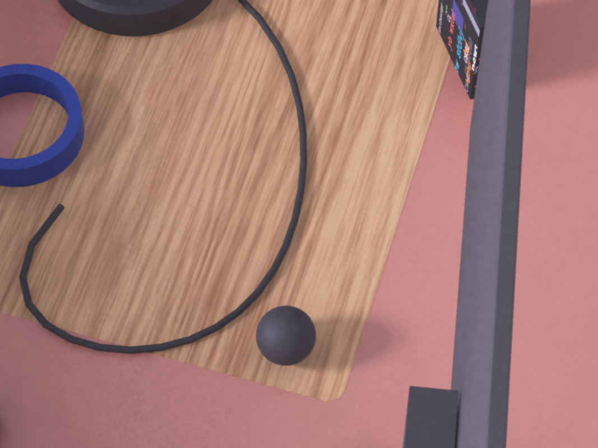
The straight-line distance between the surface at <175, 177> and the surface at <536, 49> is 1 foot.
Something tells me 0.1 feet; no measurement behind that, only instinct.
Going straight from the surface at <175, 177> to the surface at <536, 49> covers 1 foot.
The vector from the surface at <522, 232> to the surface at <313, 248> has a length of 0.5 feet.
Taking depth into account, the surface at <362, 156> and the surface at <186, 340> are 0.7 feet apart.
